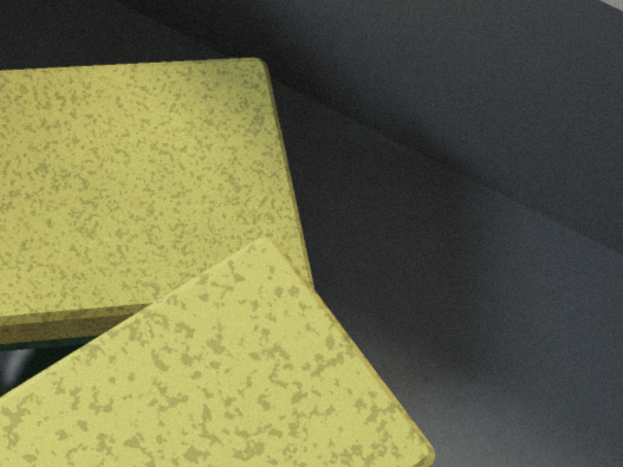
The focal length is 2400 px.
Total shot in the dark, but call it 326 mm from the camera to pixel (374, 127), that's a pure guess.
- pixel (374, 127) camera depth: 735 mm
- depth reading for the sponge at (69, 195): 654 mm
